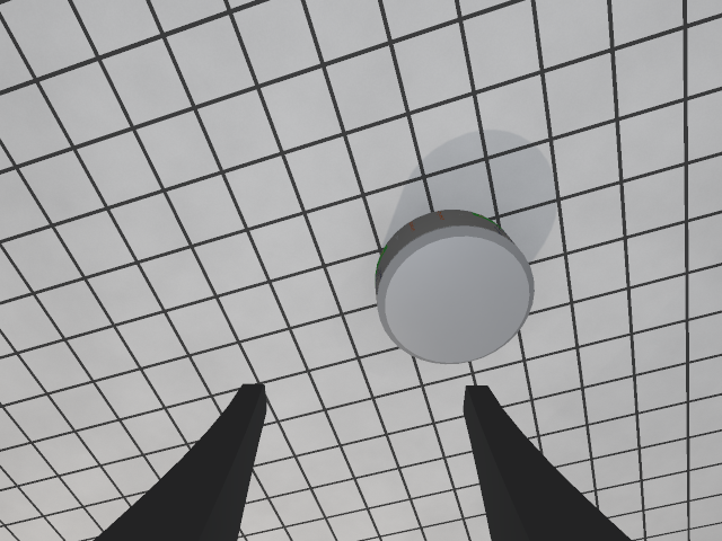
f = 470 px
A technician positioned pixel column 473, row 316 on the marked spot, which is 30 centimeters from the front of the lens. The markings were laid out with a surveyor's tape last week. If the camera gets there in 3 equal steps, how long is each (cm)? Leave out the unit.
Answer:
10
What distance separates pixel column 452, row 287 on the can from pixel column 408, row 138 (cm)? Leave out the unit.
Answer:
9.7
